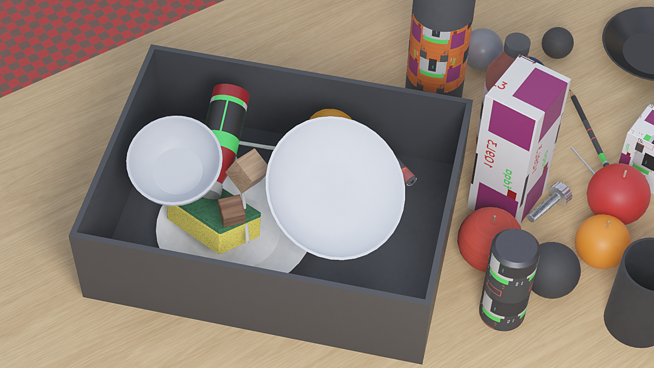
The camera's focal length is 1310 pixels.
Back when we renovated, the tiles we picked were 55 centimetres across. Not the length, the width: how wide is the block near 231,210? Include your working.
Depth ≈ 146.9 cm
Edge pixels: (219, 213), (243, 207)
Size in pixels = √((243 − 219)² + (213 − 207)²) = 25 px
Real size = depth × size in pixels / focal length = 146.9 × 25 / 1310 = 2.8 cm
